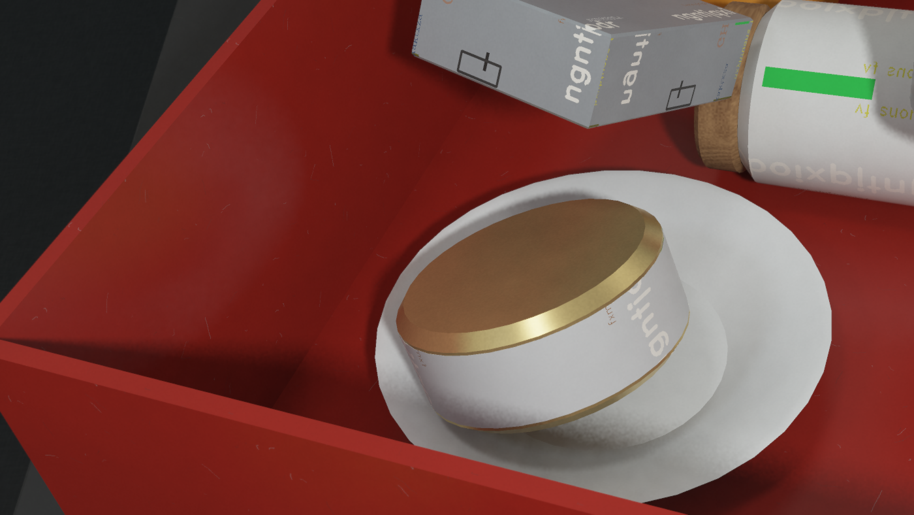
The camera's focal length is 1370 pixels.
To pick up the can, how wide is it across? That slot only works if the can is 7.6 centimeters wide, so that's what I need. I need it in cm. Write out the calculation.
Depth ~ 40.2 cm
Edge pixels: (415, 369), (675, 265)
Size in the image = sqrt((675 - 415)**2 + (369 - 265)**2) = 280 px
Real size = depth * size in the image / focal length = 40.2 * 280 / 1370 = 8.2 cm
